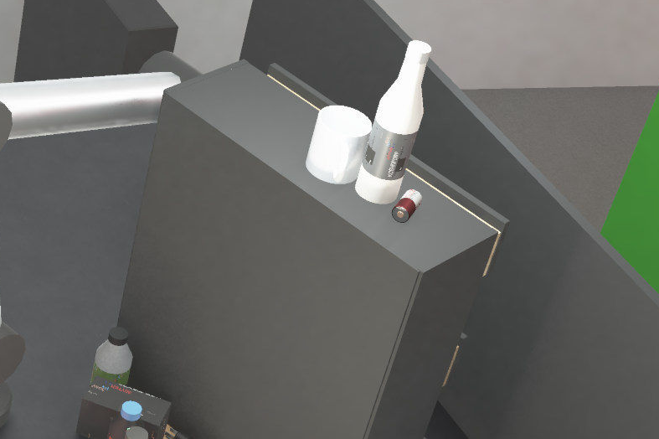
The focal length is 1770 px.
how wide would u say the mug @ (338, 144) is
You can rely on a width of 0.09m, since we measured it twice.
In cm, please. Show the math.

Actual span = 9.0 cm (as stated)
Answer: 9.0 cm
